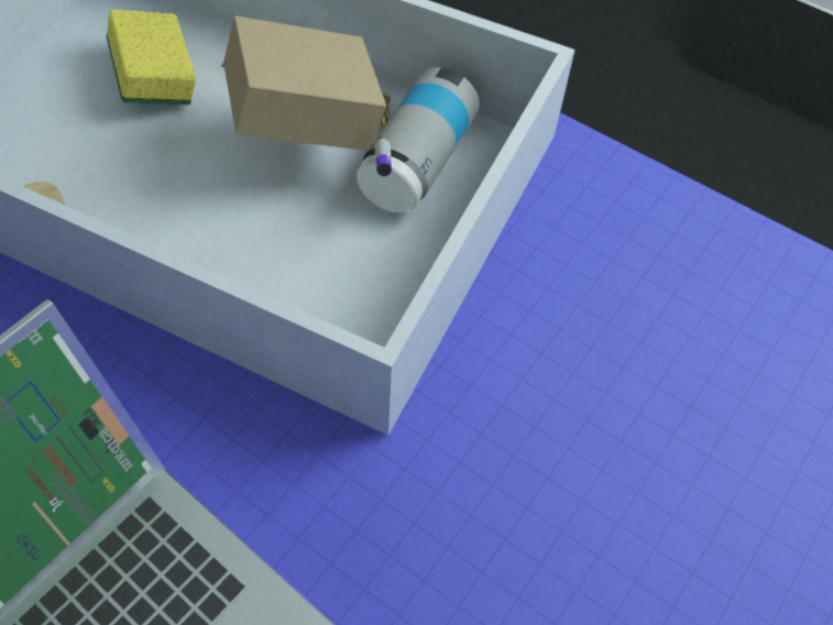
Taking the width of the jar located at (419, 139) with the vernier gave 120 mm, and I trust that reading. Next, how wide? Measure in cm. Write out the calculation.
True span = 12.0 cm (from the question)
No estimate is needed, so the answer is 12.0 cm.
